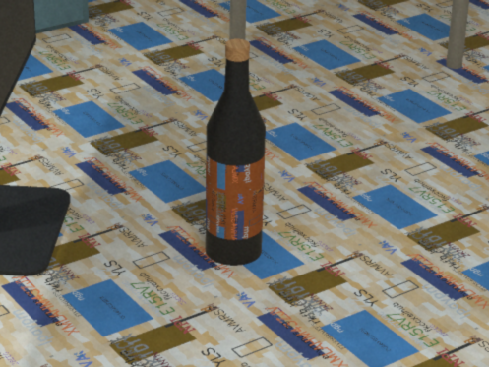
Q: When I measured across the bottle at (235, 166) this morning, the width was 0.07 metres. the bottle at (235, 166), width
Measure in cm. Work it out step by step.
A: Actual size ~ 7.0 cm, as given
Answer: 7.0 cm
